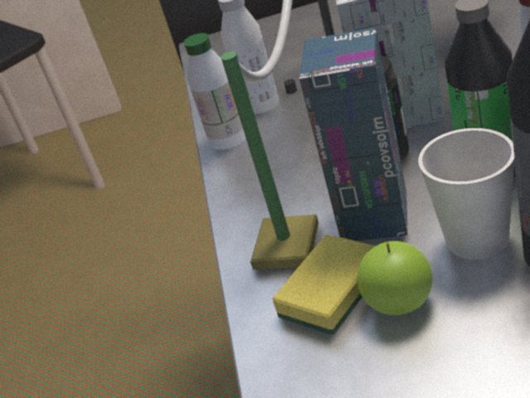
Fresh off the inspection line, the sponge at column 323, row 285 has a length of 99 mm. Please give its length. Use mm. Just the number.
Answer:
99
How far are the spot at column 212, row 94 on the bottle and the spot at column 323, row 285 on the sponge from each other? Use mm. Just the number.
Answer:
330
